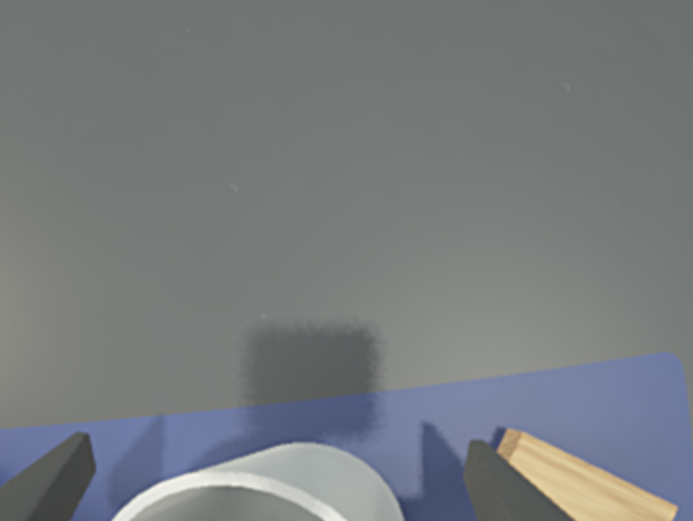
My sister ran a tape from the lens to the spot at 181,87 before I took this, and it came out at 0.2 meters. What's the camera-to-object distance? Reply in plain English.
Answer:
The spot at 181,87 is at a depth of 0.2 meters.
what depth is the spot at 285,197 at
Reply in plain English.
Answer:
The range from the camera to the spot at 285,197 is 0.183 meters.
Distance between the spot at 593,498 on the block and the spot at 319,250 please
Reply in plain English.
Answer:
The straight-line distance between the spot at 593,498 on the block and the spot at 319,250 is 0.11 meters.
